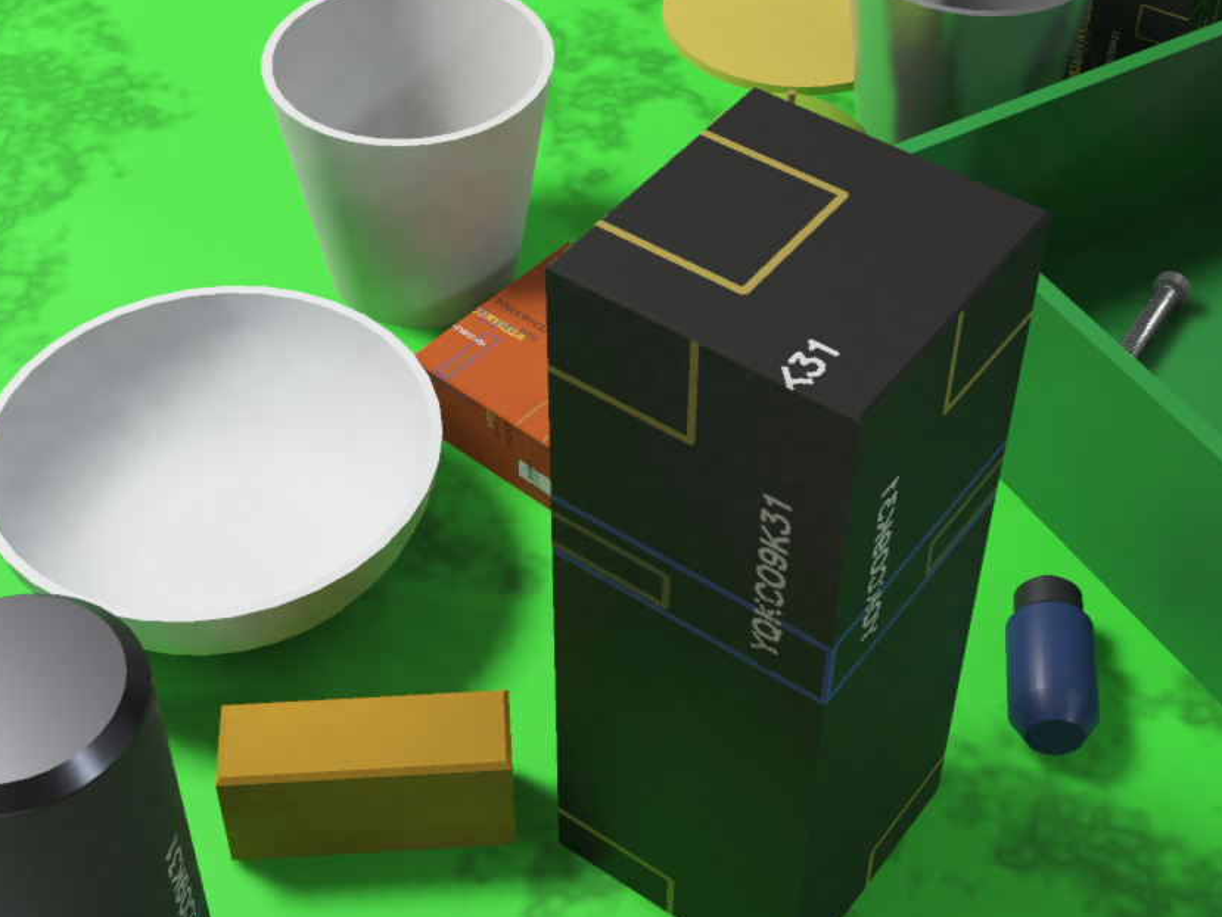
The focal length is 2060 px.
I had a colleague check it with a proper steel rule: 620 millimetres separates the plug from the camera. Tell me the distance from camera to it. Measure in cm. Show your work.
Distance from the camera: about 62.0 cm (your figure)
No estimate is needed, so the answer is 62.0 cm.
